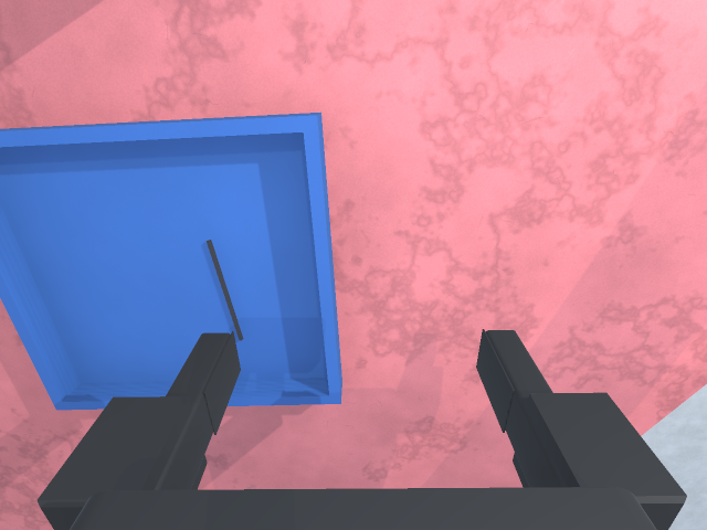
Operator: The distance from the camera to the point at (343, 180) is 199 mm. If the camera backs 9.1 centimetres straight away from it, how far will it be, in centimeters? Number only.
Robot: 29
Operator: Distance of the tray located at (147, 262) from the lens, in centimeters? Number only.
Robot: 21.8
